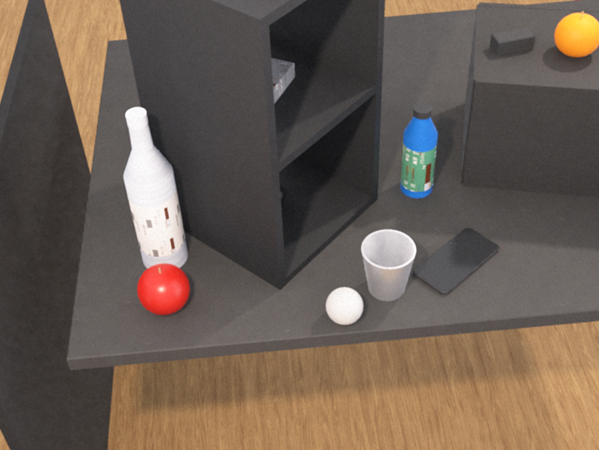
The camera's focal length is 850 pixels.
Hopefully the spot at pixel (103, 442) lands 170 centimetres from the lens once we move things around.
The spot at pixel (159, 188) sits 128 centimetres from the camera.
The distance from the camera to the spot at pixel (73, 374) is 184 centimetres.
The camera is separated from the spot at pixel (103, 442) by 208 centimetres.
